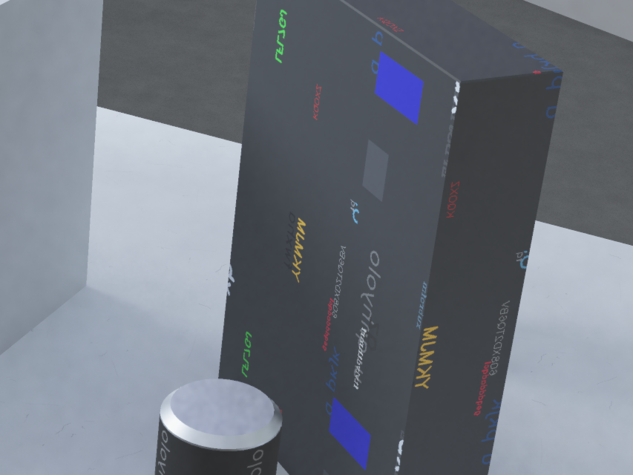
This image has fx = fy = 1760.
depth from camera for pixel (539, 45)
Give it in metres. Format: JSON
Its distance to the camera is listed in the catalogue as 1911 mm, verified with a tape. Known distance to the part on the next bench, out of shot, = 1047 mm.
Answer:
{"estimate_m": 1.911}
